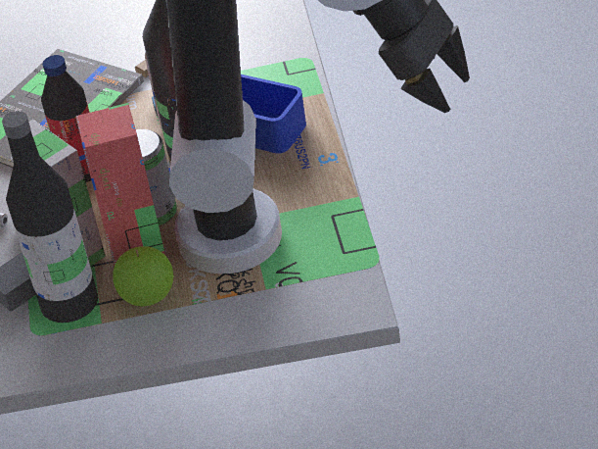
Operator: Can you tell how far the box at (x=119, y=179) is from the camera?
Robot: 1.84 metres
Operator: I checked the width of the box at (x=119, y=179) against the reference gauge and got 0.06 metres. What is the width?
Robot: 0.06 metres
